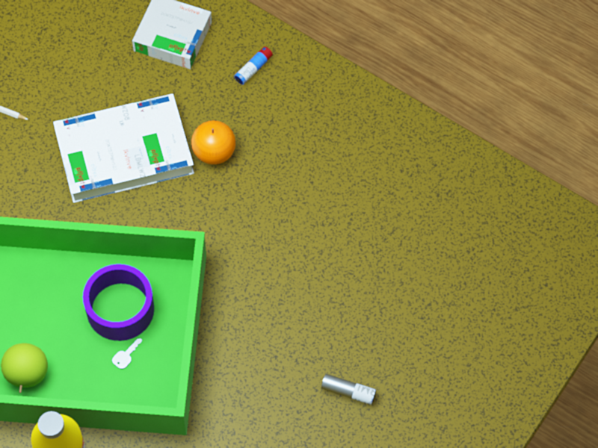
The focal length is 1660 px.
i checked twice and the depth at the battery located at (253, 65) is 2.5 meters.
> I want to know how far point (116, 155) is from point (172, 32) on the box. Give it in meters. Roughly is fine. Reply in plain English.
In the real scene, point (172, 32) on the box and point (116, 155) are separated by 0.2 meters, point to point.
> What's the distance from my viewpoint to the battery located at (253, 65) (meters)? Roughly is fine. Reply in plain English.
Measured from the camera, the battery located at (253, 65) is 2.5 meters away.
